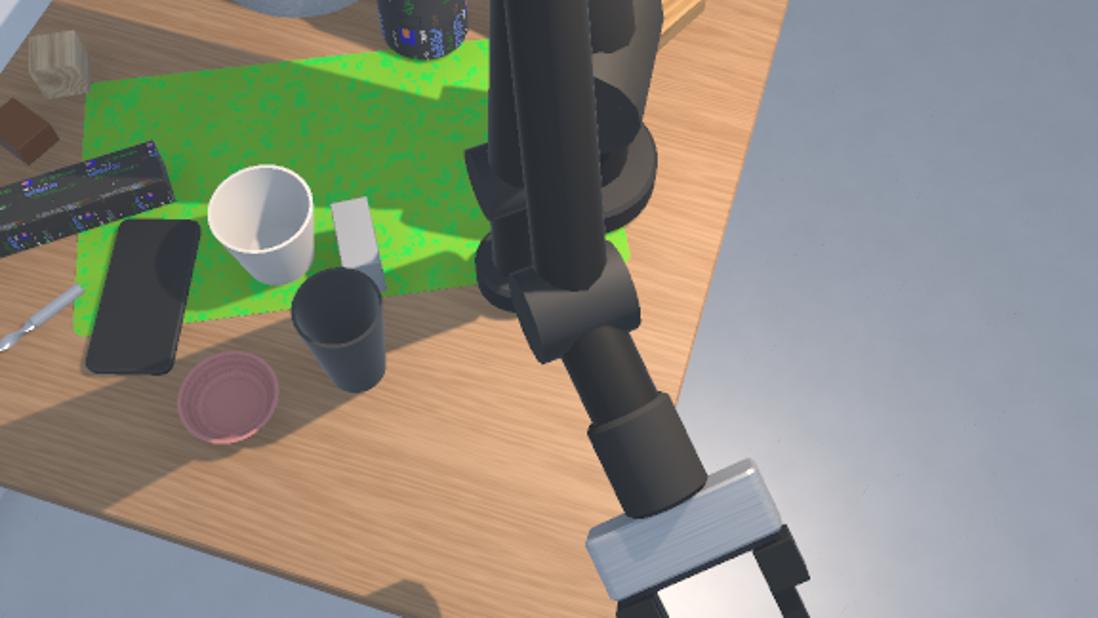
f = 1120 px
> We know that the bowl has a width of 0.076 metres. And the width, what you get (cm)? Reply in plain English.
The answer is 7.6 centimetres.
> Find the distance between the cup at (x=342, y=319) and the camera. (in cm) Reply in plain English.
The depth is 88.3 centimetres.
